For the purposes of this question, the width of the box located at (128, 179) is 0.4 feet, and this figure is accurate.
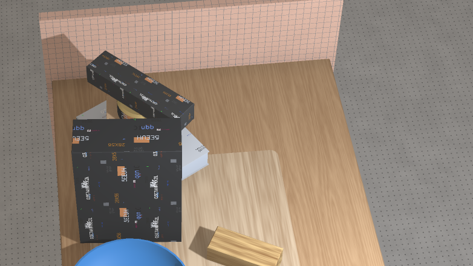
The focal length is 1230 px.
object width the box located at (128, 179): 0.4 feet.
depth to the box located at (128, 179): 4.6 feet.
